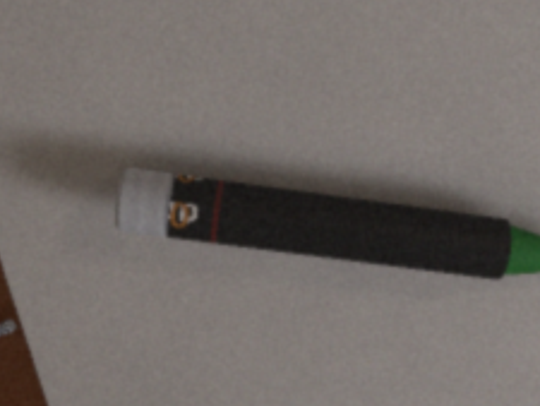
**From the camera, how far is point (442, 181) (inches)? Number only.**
7.6

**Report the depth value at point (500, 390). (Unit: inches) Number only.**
8.9

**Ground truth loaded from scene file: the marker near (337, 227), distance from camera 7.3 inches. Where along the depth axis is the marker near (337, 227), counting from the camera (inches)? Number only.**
7.3

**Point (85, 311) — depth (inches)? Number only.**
8.6

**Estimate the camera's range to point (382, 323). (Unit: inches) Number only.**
8.5

